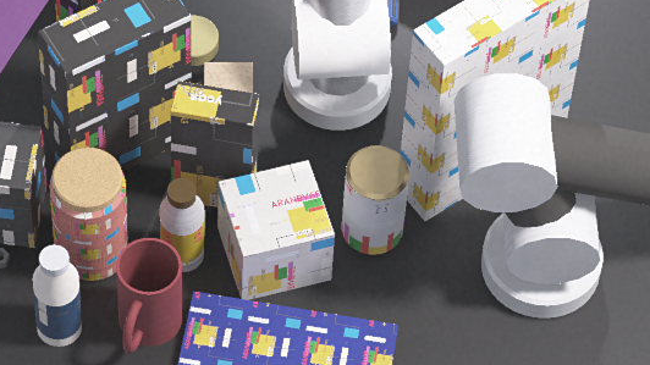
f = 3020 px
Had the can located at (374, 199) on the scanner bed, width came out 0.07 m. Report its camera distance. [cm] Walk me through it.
Actual size = 7.0 cm (your figure)
Edge pixels: (343, 197), (406, 203)
Size in pixels = √((406 − 343)² + (203 − 197)²) = 63 px
Depth = focal length × actual size / size in pixels = 3020 × 7.0 / 63 = 335.6 cm
